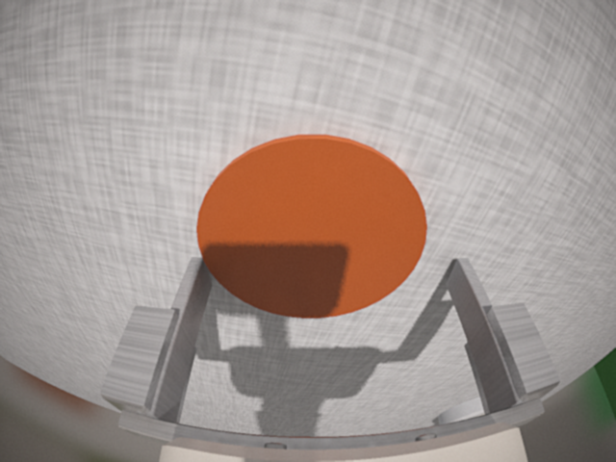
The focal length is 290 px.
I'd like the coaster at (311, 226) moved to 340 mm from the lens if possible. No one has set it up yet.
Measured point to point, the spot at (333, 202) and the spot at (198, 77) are 57 mm apart.
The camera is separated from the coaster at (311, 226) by 99 mm.
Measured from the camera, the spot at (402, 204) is 93 mm away.
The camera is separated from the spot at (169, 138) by 82 mm.
